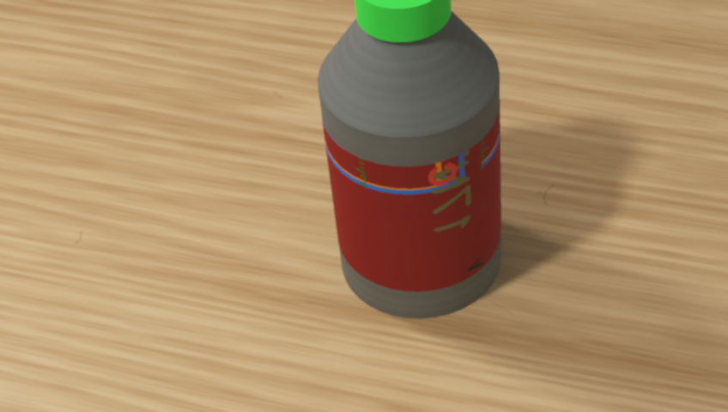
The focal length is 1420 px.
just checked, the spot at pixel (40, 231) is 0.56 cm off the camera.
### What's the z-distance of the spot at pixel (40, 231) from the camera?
0.56 cm can't be right. It looks like about 0.555 m.

